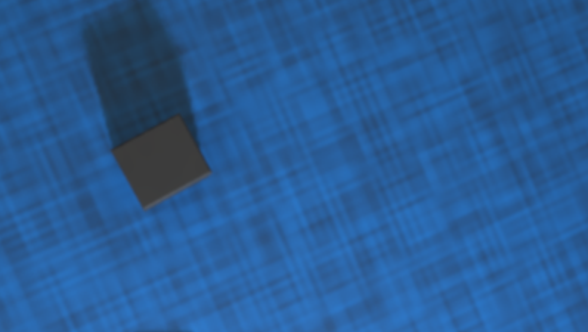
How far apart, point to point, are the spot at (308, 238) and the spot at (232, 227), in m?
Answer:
0.035 m
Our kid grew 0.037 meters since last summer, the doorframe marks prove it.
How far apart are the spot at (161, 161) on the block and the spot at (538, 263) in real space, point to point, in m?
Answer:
0.187 m
